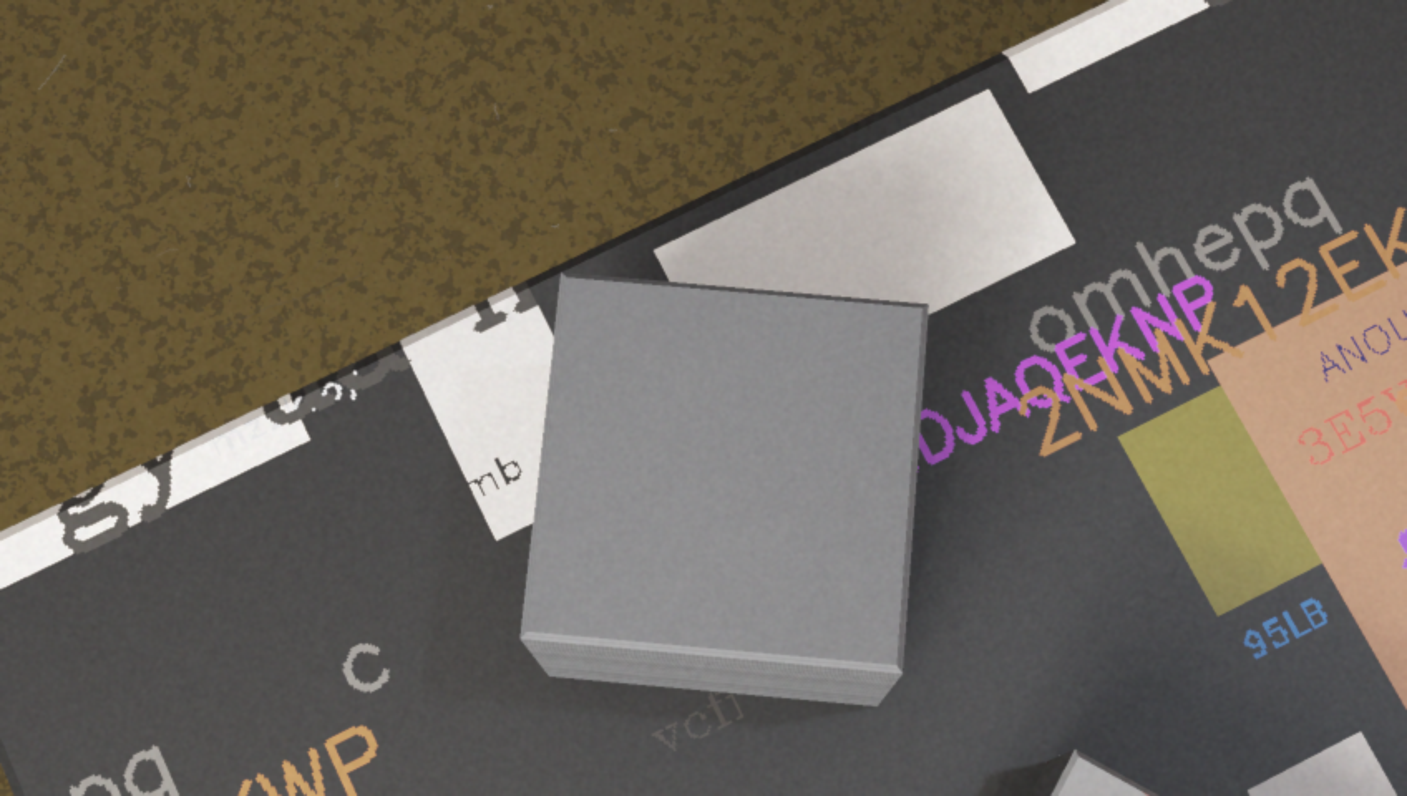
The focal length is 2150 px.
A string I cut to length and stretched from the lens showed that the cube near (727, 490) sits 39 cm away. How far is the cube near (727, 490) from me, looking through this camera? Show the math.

Distance ≈ 39.0 cm, as given
Answer: 39.0 cm
